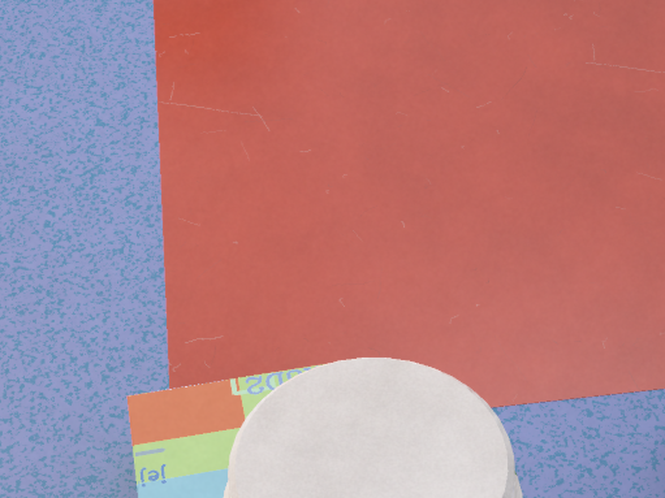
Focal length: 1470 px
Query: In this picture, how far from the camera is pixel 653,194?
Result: Along the camera's viewing axis, pixel 653,194 is 26.2 in out.
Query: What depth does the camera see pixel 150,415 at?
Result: In camera coordinates, pixel 150,415 has a depth of 21.6 in.
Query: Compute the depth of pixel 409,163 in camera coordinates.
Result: In camera coordinates, pixel 409,163 has a depth of 27.1 in.
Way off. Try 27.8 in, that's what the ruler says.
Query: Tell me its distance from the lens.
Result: The range from the camera to pixel 409,163 is 27.8 in.
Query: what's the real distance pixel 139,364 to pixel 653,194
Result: Taking depth into account, pixel 139,364 and pixel 653,194 are 9.9 in apart.
